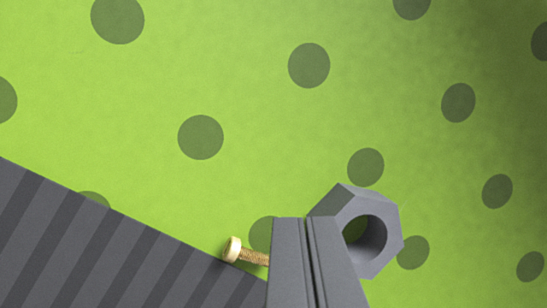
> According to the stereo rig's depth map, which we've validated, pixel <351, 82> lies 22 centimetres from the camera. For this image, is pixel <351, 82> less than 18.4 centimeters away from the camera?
nope
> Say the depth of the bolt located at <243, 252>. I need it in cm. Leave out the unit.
21.7
